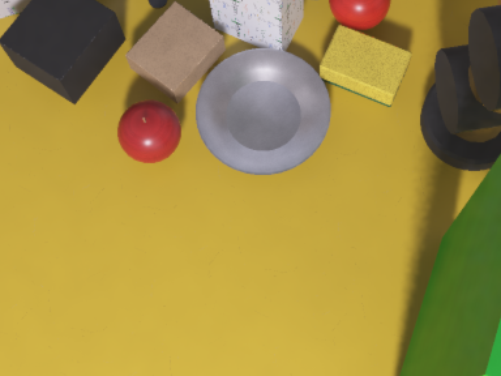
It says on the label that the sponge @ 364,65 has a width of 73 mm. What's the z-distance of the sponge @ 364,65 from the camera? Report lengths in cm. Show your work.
Physical size = 7.3 cm (as stated)
Edges: (328, 51), (401, 80)
Size in pixels = √((401 - 328)² + (80 - 51)²) = 79 px
Focal length ≈ 910 px
Distance from the camera = focal length · physical size / size in pixels = 910 · 7.3 / 79 = 84.1 cm
